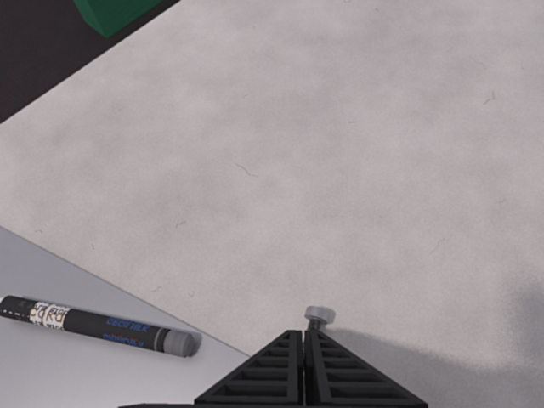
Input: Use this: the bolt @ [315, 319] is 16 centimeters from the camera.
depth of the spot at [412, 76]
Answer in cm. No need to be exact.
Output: 22
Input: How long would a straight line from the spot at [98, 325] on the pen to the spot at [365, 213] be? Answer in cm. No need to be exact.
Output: 11
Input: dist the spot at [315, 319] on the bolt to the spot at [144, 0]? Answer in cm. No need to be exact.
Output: 147
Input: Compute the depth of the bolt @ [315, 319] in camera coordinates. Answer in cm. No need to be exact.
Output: 16
